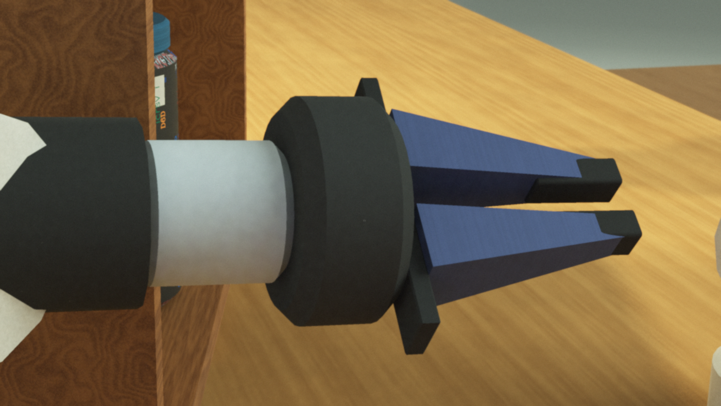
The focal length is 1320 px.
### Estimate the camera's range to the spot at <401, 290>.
Around 37.9 cm.

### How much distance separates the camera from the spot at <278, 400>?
Around 61.2 cm.

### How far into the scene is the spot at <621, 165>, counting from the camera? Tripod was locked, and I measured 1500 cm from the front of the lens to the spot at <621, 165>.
It looks closer to 100.6 cm, so I'd double-check that 1500 cm.

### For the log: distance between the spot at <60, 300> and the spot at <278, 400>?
Around 27 cm.

